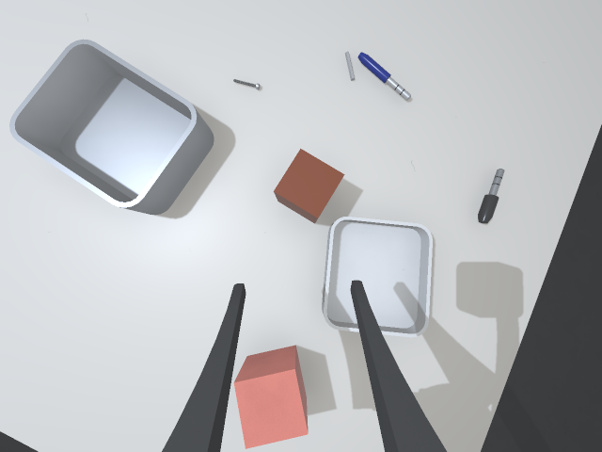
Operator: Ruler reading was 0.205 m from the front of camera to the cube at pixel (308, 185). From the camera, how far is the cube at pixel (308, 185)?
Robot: You said it's 0.205 m.
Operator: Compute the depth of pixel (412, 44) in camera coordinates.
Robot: Depth: 0.265 m.
